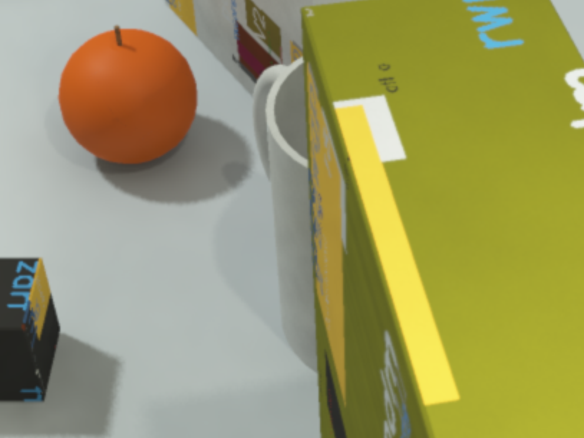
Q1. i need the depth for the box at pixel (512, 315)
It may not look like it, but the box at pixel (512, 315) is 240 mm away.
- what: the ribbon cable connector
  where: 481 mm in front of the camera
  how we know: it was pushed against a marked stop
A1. 240 mm

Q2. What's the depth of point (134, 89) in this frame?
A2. Roughly 594 mm

